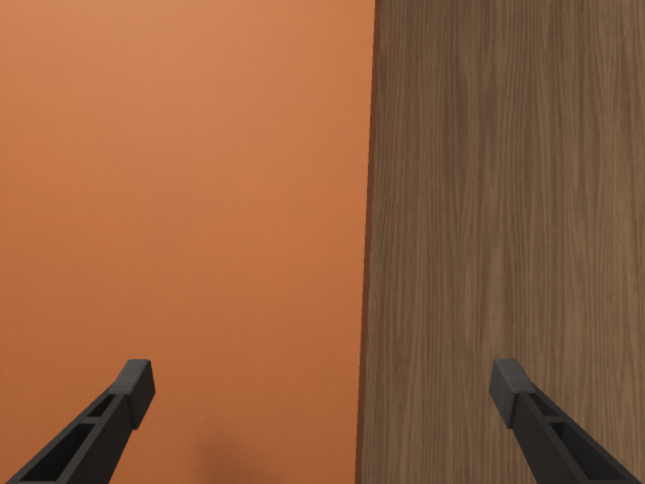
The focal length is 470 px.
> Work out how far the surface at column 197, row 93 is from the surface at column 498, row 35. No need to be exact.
About 1.13 metres apart.
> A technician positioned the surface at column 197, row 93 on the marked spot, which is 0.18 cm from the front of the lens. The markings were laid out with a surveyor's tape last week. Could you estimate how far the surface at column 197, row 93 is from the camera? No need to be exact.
About 0.18 metres, going by the photo. Is 0.18 cm a typo?
